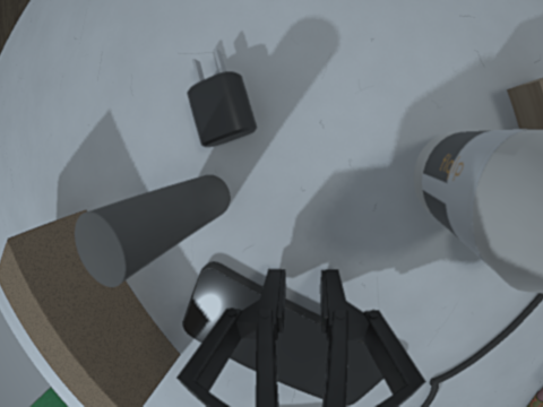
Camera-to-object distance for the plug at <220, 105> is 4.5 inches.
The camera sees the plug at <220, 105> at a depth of 4.5 inches.
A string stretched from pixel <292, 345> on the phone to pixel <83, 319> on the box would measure 5.4 inches.
